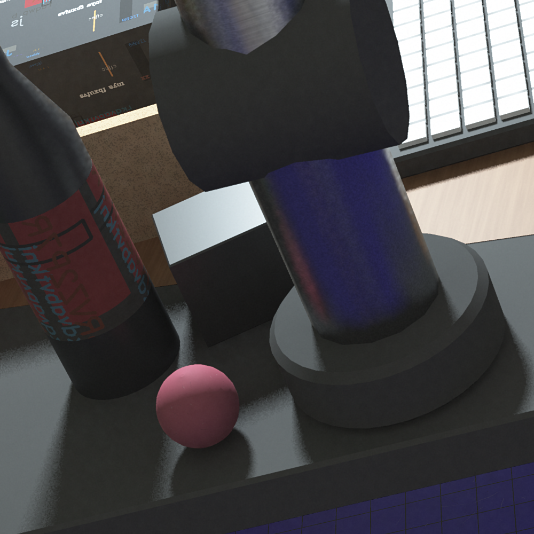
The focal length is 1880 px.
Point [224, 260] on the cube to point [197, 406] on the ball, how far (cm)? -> It comes to 9.4 cm.
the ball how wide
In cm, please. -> It's about 3.9 cm across.
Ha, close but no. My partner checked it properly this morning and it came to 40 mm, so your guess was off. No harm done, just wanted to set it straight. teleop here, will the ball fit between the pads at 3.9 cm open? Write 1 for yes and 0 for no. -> 0
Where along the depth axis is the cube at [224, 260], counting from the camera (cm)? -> It's 96.2 cm away.
